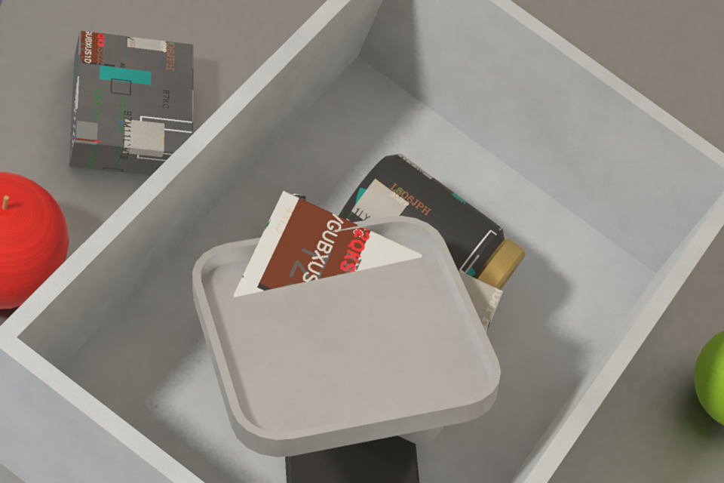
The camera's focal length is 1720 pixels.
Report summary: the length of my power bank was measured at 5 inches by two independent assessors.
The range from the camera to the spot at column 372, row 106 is 44 inches.
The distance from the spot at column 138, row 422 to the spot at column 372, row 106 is 11 inches.
